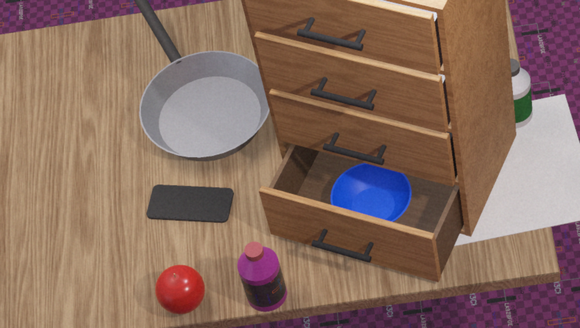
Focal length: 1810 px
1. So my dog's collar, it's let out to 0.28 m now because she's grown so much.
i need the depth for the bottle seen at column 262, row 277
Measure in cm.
290 centimetres.
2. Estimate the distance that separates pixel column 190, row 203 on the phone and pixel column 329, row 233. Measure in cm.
29 centimetres.
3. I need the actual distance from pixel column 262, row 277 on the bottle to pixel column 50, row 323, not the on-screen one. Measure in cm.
39 centimetres.
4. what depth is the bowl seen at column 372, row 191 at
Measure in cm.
307 centimetres.
